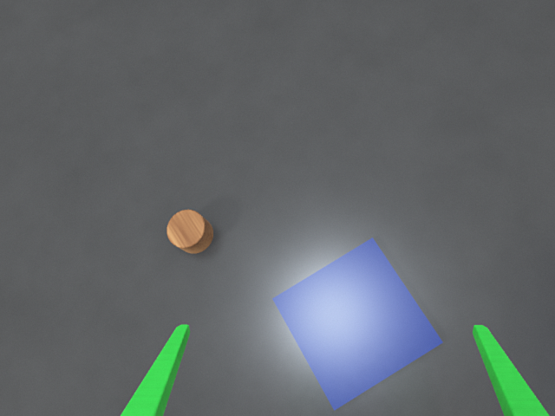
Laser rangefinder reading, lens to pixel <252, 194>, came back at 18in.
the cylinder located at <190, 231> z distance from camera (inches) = 16.8
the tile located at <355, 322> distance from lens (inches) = 15.6
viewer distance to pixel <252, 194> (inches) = 18
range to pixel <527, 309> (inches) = 14.9
